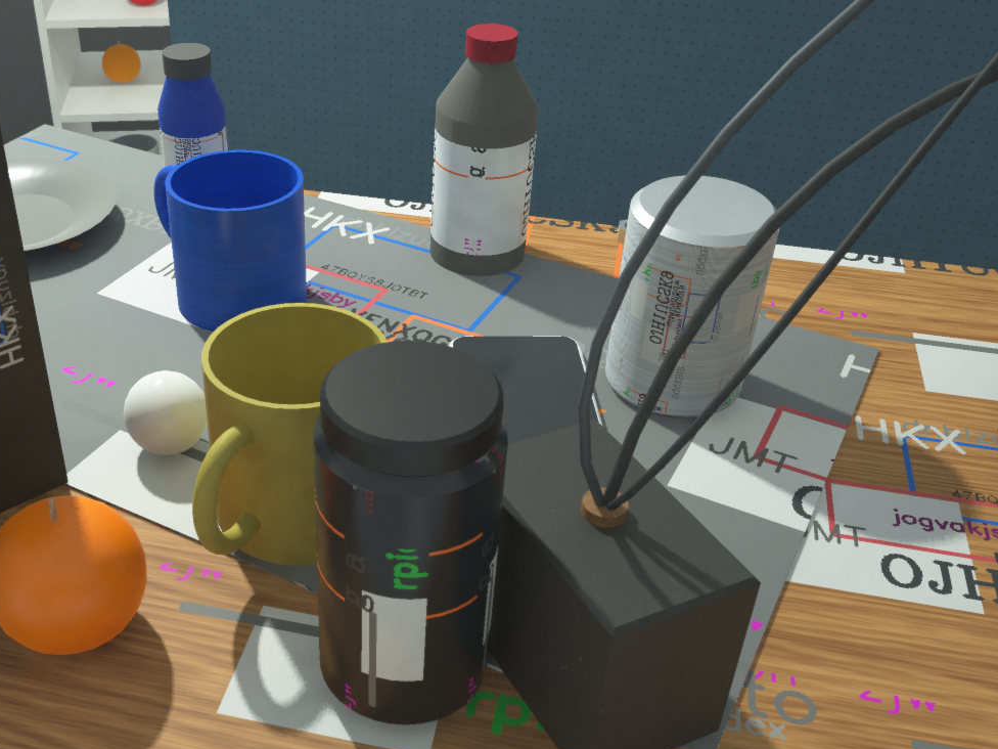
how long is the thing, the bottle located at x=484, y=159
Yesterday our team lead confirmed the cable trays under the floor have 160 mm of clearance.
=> 153 mm.
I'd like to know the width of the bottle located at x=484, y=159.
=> 60 mm.
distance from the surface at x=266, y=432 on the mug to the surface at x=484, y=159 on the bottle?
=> 284 mm.
